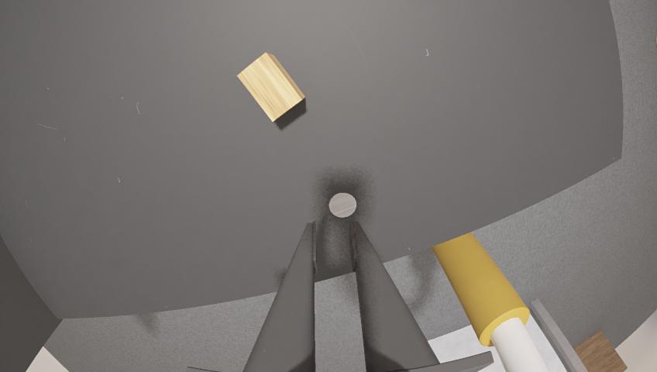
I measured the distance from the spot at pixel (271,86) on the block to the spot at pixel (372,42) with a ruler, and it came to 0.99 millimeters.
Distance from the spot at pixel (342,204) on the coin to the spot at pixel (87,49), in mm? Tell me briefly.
I'd say 311 millimeters.
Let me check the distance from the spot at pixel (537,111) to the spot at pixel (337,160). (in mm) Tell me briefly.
My estimate is 208 millimeters.
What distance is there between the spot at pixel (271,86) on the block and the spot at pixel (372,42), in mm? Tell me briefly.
0.99 millimeters can't be right. It looks like about 87 millimeters.
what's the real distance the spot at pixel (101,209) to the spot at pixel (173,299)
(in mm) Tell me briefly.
About 148 millimeters, straight-line.
